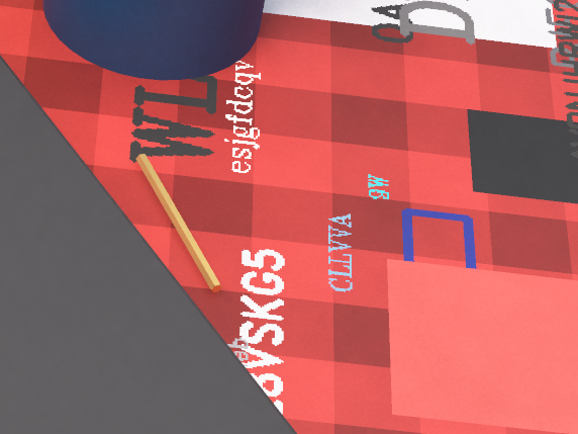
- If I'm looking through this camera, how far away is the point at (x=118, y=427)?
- 57.9 cm
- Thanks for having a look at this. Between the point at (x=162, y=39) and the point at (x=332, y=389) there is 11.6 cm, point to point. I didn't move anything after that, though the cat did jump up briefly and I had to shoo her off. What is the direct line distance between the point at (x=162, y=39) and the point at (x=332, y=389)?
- 11.6 cm
